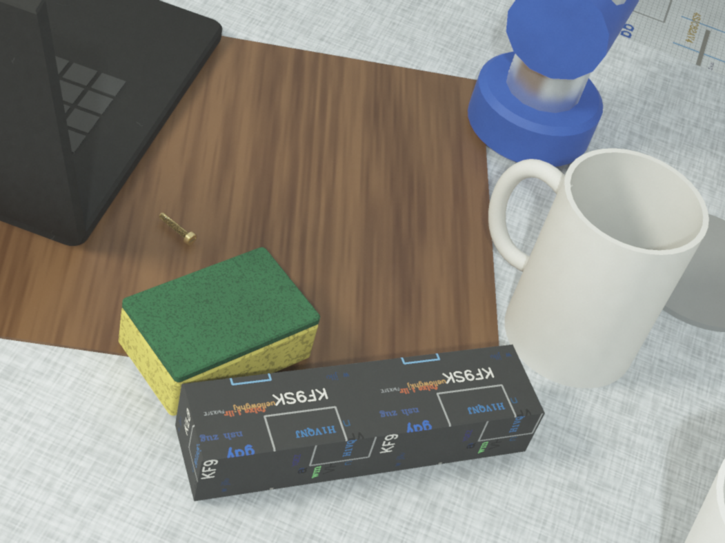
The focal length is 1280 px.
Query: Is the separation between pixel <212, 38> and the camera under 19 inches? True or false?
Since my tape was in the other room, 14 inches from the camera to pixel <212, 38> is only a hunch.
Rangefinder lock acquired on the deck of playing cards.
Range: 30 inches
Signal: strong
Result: false
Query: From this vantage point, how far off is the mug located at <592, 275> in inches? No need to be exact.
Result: 26 inches
